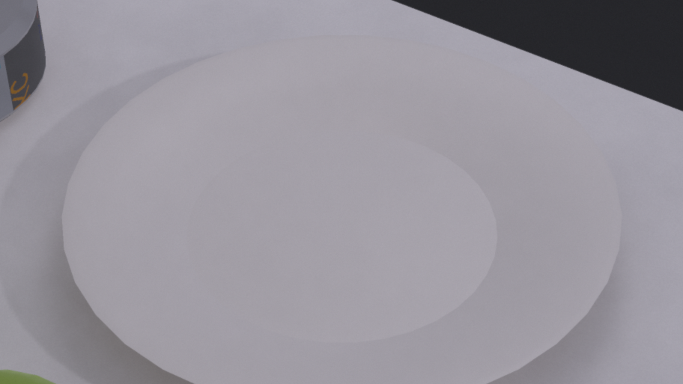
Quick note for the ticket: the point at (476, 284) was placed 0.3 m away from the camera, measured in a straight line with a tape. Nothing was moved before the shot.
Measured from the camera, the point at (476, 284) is 0.3 m away.
